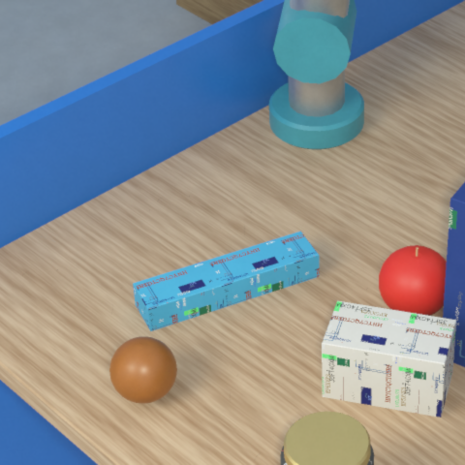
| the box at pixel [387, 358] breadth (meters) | 0.13 |
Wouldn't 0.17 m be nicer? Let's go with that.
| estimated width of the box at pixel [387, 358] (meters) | 0.13 |
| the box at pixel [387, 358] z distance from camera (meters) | 1.39 |
